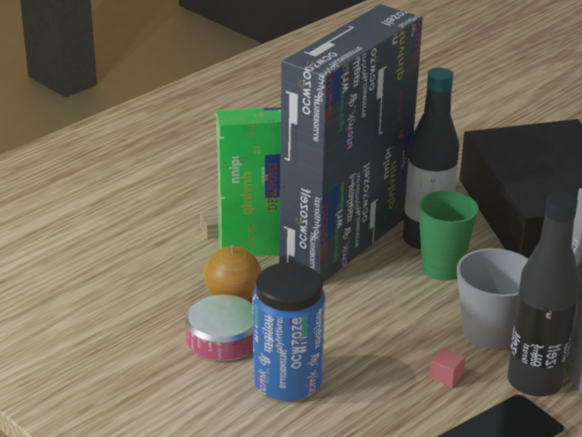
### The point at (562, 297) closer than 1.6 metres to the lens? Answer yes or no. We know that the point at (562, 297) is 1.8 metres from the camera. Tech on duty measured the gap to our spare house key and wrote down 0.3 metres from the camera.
No.

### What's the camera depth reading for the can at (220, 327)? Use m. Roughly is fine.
Approximately 1.9 metres.

